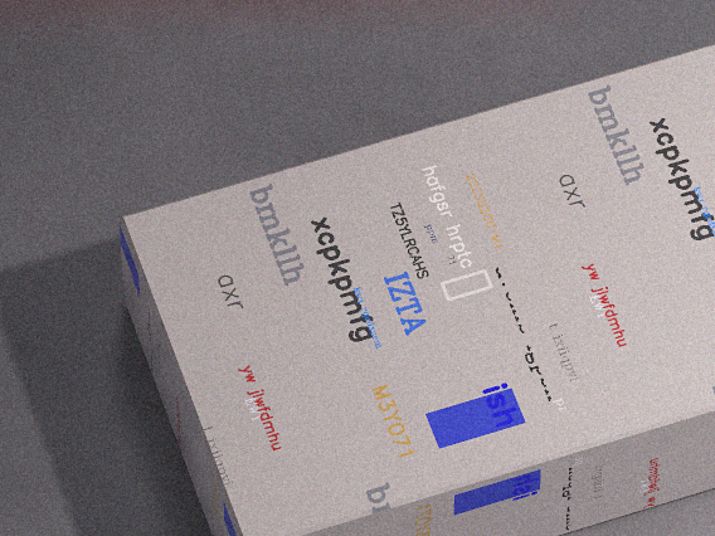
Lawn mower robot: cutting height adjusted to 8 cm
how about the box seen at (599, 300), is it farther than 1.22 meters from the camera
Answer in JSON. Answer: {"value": true}
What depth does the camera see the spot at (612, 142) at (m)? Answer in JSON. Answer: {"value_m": 1.46}
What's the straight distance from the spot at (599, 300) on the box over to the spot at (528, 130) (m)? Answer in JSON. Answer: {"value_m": 0.05}
